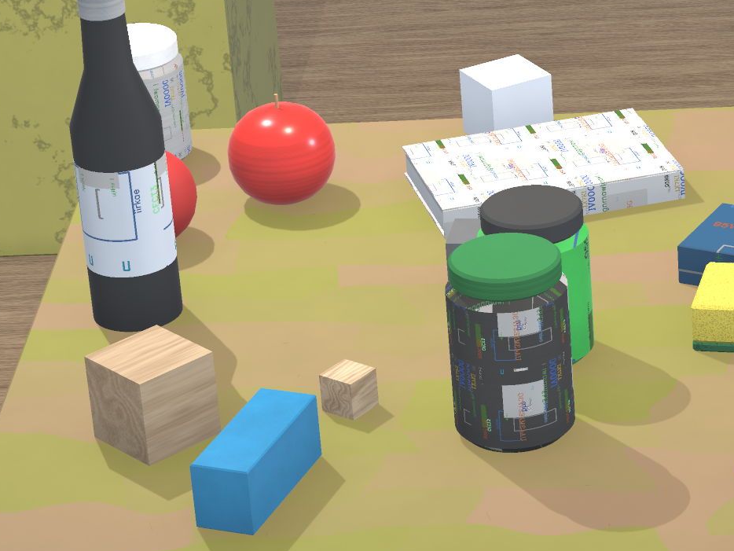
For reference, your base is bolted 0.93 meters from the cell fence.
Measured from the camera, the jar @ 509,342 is 1.92 meters away.
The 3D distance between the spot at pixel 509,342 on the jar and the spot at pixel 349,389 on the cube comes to 0.13 meters.
